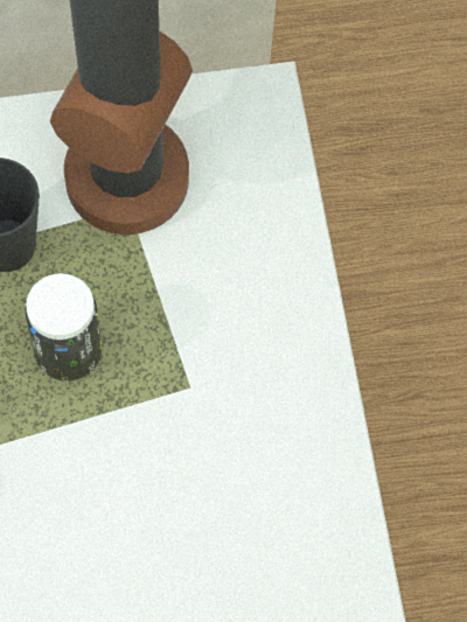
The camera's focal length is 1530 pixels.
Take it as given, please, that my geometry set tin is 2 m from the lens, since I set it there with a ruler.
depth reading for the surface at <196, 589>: 1.5 m
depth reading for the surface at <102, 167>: 1.6 m
